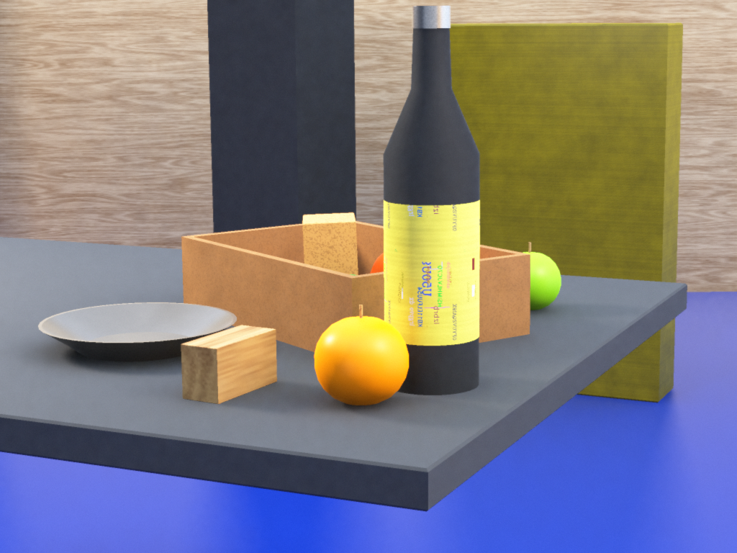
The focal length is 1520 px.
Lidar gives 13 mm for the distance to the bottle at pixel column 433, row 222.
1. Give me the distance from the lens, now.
13 mm can't be right. It looks like about 1173 mm.
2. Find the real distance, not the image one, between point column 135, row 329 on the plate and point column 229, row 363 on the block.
Roughly 263 mm.
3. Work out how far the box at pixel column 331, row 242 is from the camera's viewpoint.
Roughly 1417 mm.
